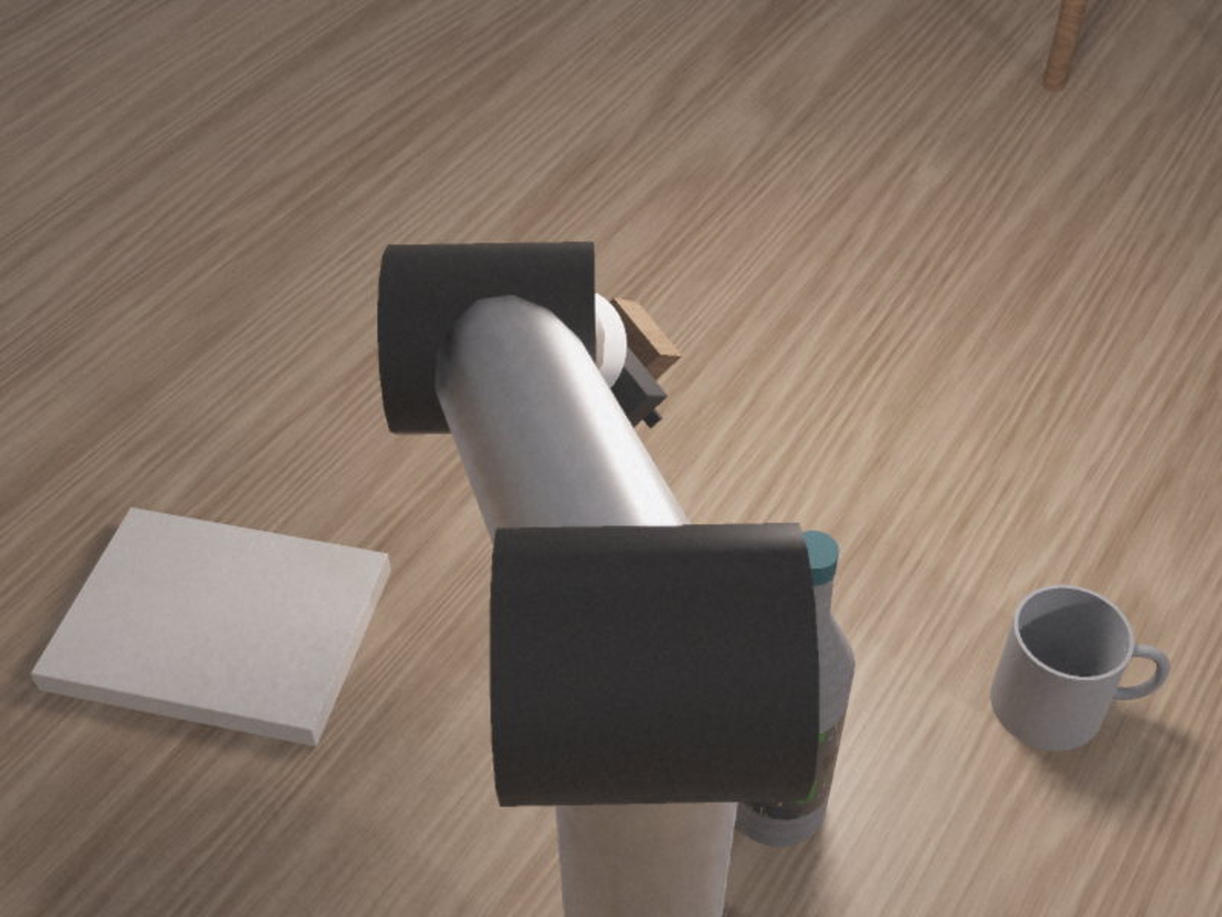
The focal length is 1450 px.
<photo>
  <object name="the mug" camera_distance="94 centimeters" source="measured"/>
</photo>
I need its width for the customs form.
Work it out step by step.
Depth ≈ 94.0 cm (as stated)
Edges: (1006, 728), (1121, 612)
Size in pixels = sqrt((1121 - 1006)^2 + (728 - 612)^2) = 163 px
Actual size = depth * size in pixels / focal length = 94.0 * 163 / 1450 = 10.6 cm
